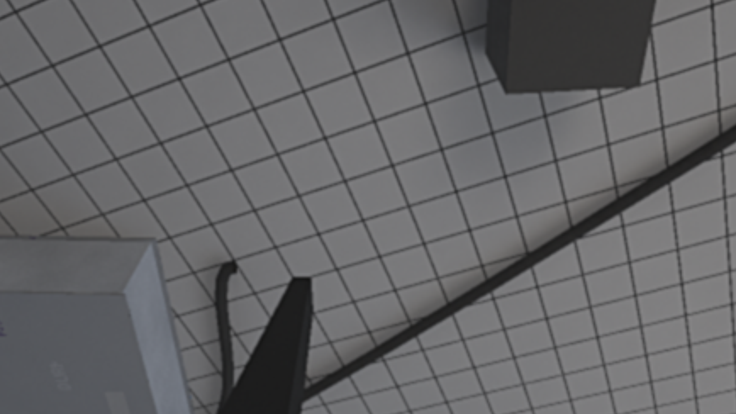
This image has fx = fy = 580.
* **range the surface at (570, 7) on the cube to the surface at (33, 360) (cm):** 22.9
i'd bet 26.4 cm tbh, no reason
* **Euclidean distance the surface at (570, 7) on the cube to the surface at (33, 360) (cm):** 22.9
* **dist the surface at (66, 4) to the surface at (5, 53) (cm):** 3
